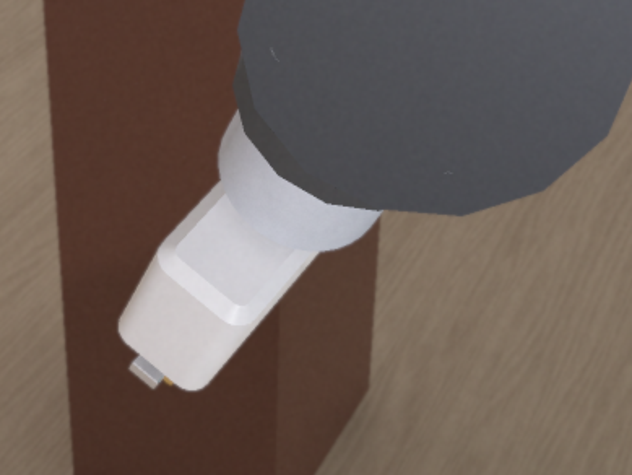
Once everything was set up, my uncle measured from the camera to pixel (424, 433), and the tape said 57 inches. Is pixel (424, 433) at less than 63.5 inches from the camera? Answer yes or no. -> Yes.
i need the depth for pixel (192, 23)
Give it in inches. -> 43.2
